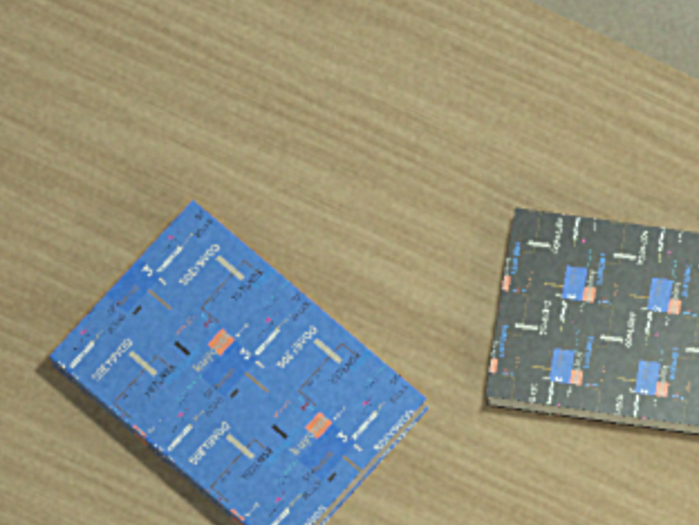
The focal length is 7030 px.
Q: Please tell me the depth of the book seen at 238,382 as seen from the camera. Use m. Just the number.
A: 5.39
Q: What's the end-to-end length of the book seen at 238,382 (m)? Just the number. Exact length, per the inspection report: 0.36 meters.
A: 0.36
